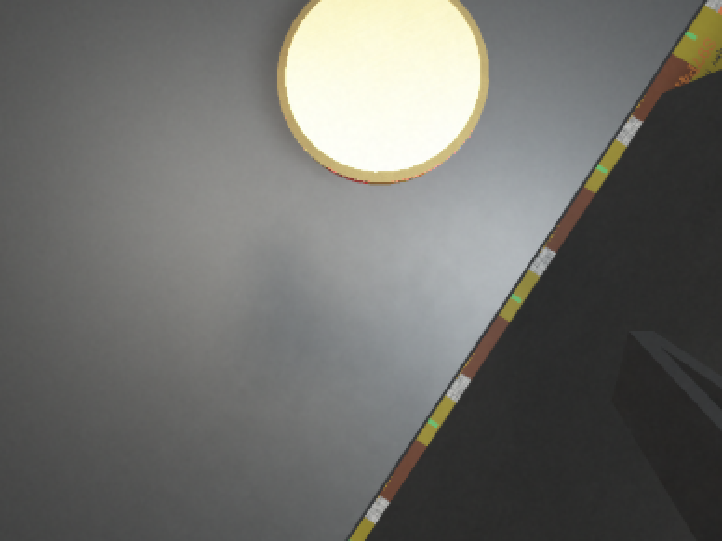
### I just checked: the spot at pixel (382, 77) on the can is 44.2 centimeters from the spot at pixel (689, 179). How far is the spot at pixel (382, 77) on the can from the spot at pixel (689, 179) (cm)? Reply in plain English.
From the spot at pixel (382, 77) on the can to the spot at pixel (689, 179) it is 44.2 centimeters.

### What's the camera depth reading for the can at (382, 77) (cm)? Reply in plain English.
In camera coordinates, the can at (382, 77) has a depth of 22.8 centimeters.

